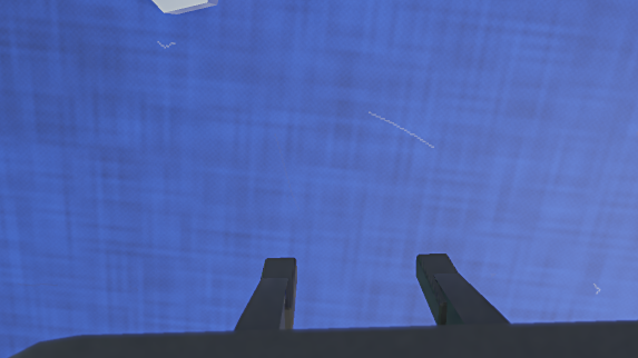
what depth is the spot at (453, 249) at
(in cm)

23.6 cm from the camera.

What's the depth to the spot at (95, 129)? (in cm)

It's 22.2 cm away.

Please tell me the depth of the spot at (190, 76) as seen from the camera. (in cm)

21.3 cm.

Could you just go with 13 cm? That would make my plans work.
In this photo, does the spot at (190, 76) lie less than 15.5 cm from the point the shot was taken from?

No

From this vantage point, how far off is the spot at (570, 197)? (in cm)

Looks like 22.6 cm.

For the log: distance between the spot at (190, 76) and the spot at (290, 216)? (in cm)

About 8.2 cm apart.

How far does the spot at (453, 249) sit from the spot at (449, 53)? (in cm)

It comes to 9.7 cm.

